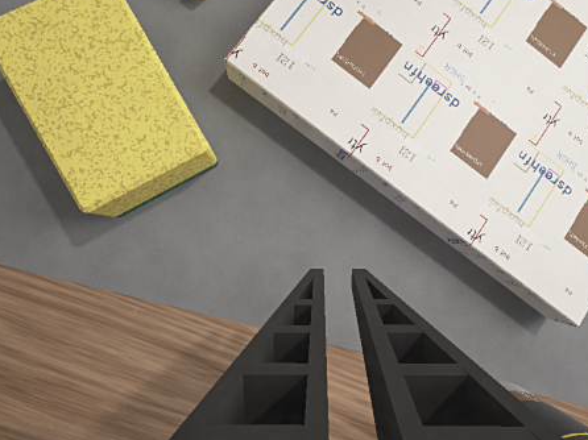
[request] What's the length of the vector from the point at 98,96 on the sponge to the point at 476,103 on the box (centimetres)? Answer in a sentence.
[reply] A string stretched from the point at 98,96 on the sponge to the point at 476,103 on the box would measure 18.3 cm.
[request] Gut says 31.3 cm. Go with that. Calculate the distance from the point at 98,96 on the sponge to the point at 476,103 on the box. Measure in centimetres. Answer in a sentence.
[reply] The 3D distance between the point at 98,96 on the sponge and the point at 476,103 on the box comes to 18.3 cm.
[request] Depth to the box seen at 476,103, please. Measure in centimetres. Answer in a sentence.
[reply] Along the camera's viewing axis, the box seen at 476,103 is 19.1 cm out.
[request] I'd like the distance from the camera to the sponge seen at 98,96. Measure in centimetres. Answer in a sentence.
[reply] The distance from the camera to the sponge seen at 98,96 is 16.2 cm.
